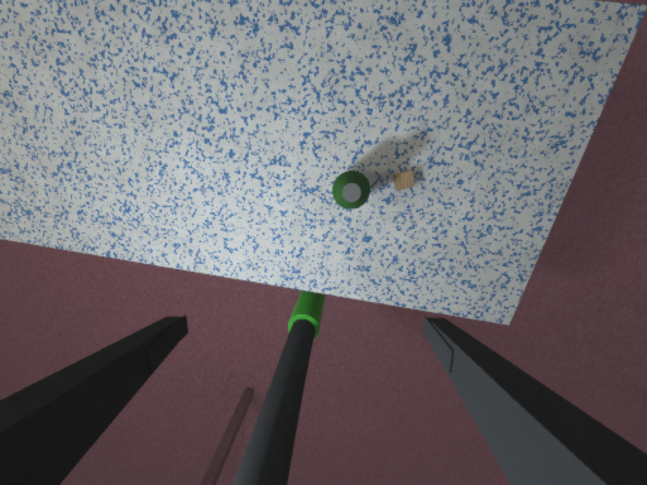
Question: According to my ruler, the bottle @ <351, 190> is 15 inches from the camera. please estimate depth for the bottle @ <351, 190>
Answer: 15 inches

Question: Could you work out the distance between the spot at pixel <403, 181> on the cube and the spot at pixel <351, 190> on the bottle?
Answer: 7.5 inches

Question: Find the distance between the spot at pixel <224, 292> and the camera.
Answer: 65.4 inches

